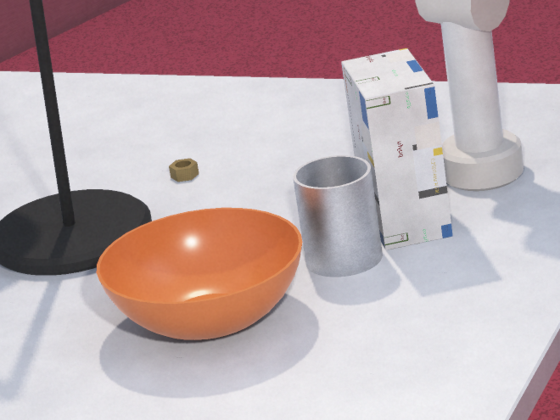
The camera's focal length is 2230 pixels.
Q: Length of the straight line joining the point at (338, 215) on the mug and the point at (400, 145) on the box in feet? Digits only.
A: 0.3
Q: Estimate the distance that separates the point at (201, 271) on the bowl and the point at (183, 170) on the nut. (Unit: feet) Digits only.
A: 0.8
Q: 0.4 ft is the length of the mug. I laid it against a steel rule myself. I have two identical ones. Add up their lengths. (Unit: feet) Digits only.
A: 0.8
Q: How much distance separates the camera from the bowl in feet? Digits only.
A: 7.2
